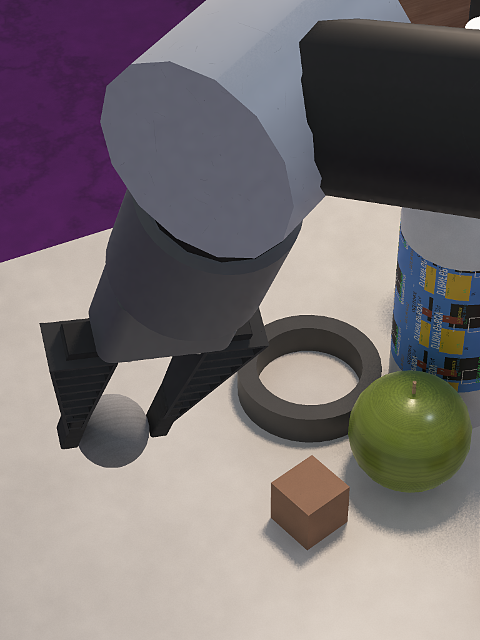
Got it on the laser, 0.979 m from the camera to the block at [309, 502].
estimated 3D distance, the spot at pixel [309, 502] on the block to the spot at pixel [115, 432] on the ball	0.221 m
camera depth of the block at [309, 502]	0.979 m
